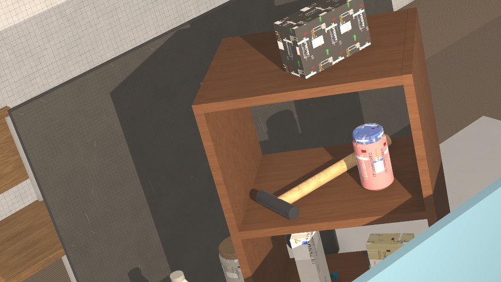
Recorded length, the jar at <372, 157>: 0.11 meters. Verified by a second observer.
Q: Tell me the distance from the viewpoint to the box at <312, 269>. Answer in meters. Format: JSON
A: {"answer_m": 1.78}
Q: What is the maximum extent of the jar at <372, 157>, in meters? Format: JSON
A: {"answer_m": 0.11}
